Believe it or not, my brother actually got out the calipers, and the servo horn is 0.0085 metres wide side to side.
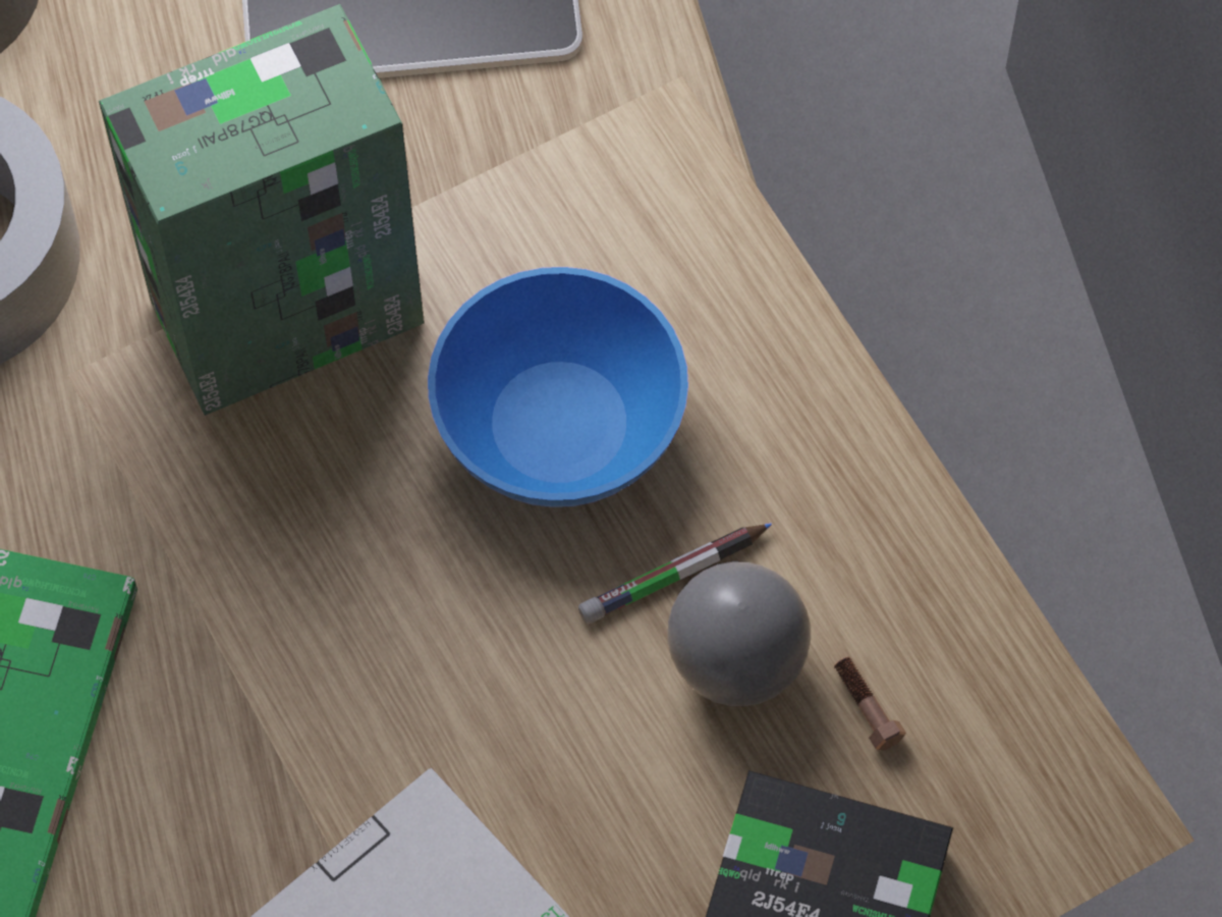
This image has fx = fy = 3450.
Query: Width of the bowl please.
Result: 0.11 metres
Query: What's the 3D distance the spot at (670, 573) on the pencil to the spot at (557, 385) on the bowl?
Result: 0.1 metres
